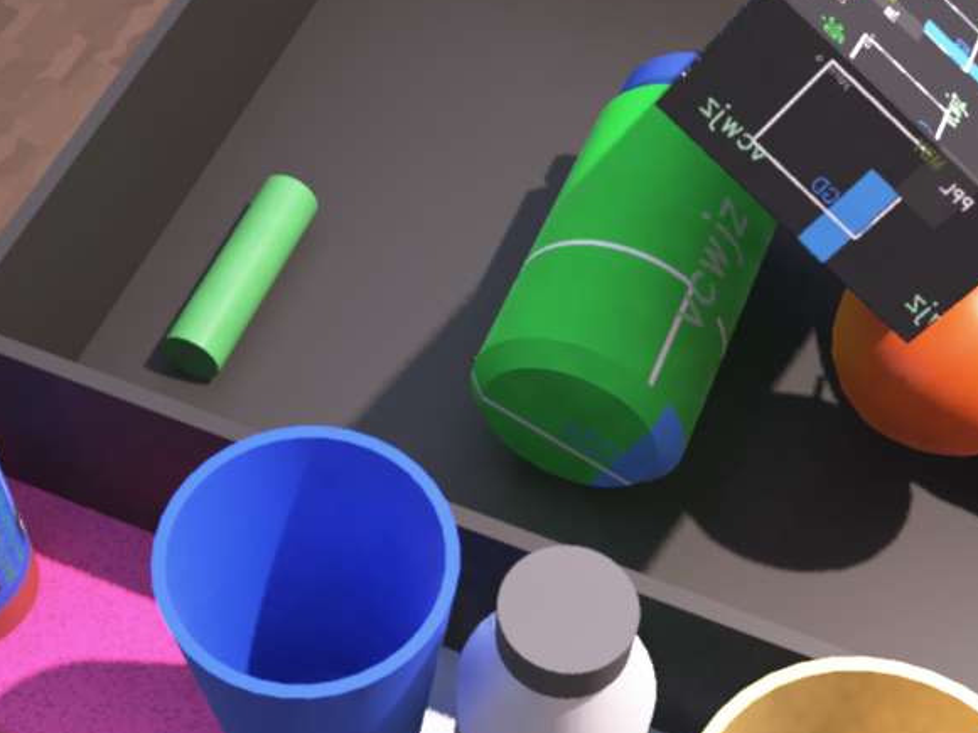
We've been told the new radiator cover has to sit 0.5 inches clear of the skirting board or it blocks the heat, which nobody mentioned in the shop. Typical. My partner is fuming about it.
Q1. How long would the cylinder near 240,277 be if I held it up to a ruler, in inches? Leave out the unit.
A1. 3

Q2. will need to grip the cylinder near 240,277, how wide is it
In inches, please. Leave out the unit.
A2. 0.7

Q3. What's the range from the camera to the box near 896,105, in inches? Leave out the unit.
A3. 14.2

